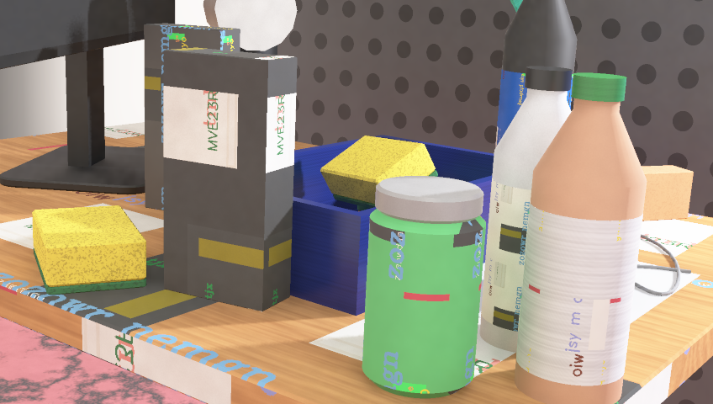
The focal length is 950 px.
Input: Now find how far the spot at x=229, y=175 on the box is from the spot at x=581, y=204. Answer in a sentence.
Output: Going straight from the spot at x=229, y=175 on the box to the spot at x=581, y=204 covers 26.6 cm.
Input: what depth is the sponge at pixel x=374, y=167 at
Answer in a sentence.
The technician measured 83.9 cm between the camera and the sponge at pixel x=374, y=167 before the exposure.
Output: The sponge at pixel x=374, y=167 sits 83.9 cm from the camera.
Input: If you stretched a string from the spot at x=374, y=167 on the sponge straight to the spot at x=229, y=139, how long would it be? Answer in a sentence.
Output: The segment joining the spot at x=374, y=167 on the sponge and the spot at x=229, y=139 has a length of 19.2 cm.
